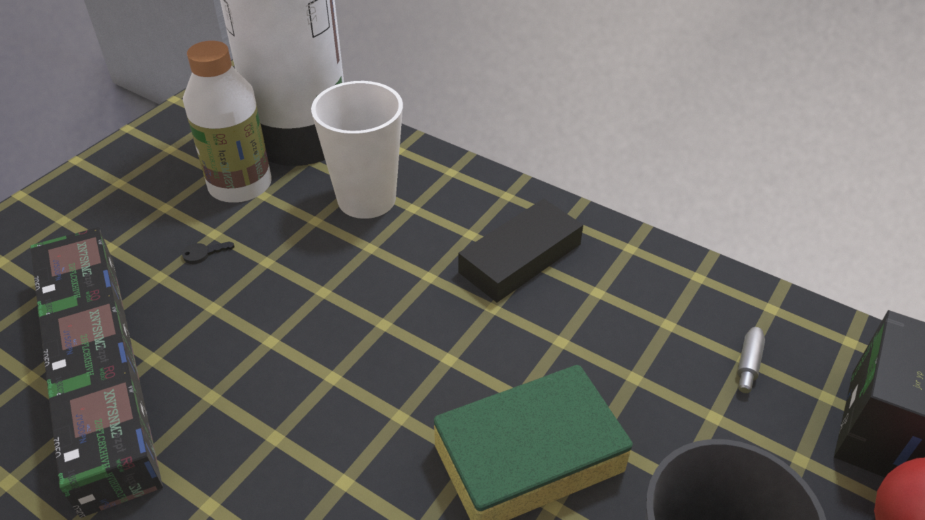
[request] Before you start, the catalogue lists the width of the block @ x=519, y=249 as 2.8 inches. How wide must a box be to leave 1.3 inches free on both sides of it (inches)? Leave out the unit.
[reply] 5.4
